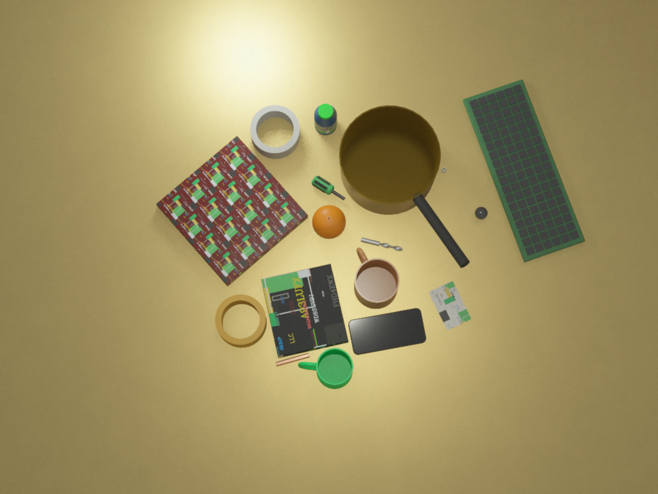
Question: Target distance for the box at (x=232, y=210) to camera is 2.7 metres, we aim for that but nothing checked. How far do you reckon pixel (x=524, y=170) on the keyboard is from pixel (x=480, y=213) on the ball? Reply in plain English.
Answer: It comes to 0.13 metres.

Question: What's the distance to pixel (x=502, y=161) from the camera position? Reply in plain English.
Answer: 3.17 metres, roughly.

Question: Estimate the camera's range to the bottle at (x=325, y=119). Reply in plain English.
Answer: I'd say 3.1 metres.

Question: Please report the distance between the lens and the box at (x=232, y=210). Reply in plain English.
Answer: Estimated at 3.14 metres.

